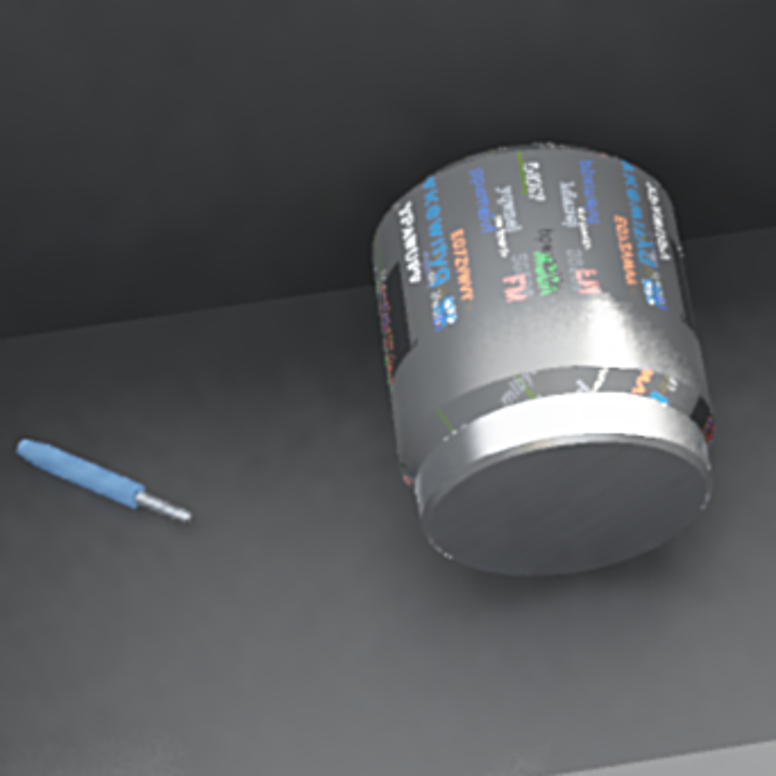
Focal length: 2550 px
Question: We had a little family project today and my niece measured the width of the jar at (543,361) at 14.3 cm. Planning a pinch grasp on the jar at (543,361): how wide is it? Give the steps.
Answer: Real size ≈ 14.3 cm (as stated)
No estimate is needed, so the answer is 14.3 cm.
